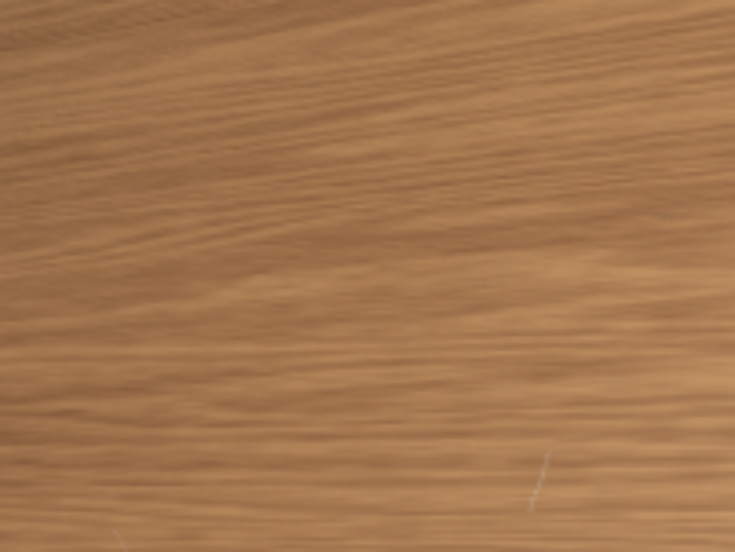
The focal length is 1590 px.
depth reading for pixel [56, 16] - 61.9 centimetres
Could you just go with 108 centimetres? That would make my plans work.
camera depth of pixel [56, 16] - 61.9 centimetres
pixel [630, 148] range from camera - 46.5 centimetres
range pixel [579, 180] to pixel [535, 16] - 7.4 centimetres
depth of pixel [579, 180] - 46.5 centimetres
